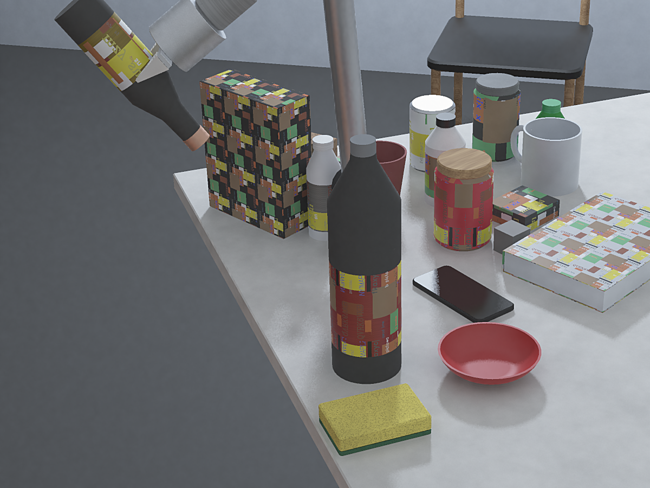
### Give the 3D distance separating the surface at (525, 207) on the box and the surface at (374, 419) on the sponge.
approx 0.57 m

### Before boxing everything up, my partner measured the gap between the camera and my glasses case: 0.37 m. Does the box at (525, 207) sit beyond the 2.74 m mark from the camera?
No.

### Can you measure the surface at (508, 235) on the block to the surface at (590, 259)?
approx 0.13 m

